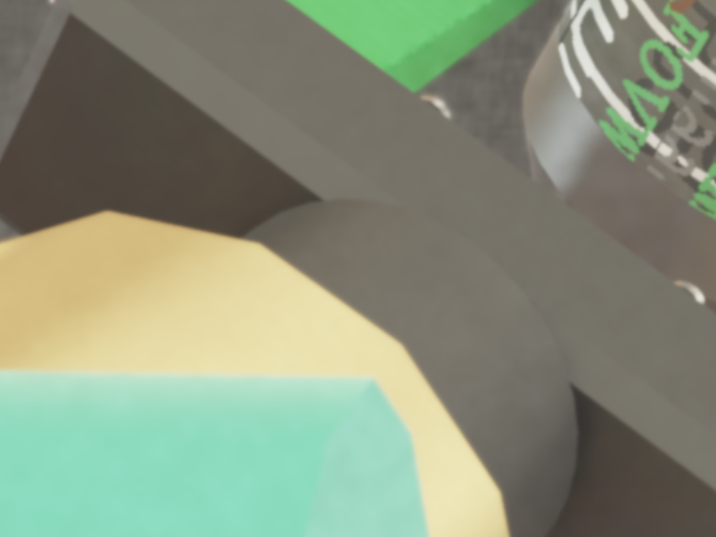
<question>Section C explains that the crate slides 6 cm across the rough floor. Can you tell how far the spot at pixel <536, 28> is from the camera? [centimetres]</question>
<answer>276.3 cm</answer>
